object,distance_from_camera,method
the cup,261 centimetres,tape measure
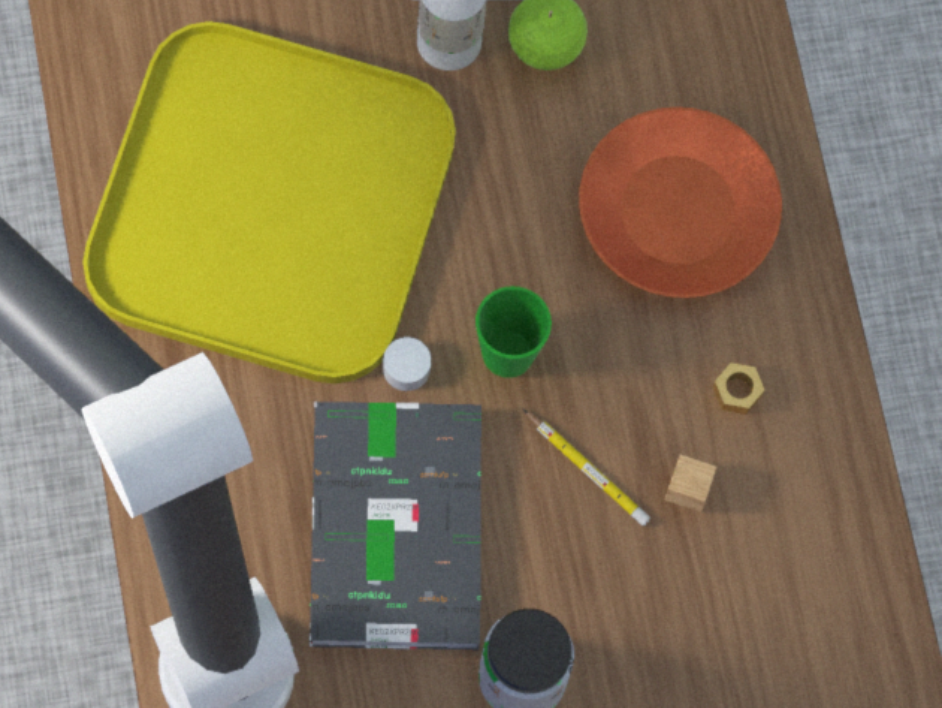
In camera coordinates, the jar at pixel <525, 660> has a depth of 243 centimetres.
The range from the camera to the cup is 261 centimetres.
